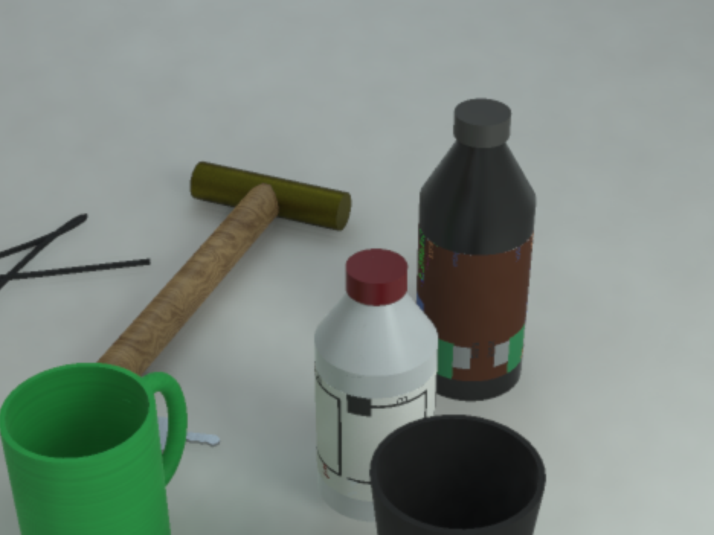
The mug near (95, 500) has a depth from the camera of 63cm.
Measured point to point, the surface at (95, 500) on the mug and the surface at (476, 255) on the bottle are 25cm apart.
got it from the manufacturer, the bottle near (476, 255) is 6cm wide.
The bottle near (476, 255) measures 6cm across.
